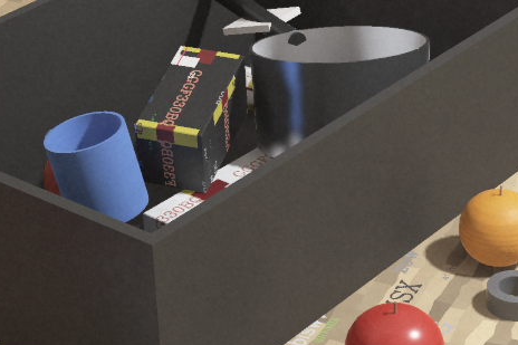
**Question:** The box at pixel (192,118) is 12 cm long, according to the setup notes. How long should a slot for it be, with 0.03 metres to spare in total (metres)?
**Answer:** 0.15 metres

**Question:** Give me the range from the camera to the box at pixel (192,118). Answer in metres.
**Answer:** 1.23 metres

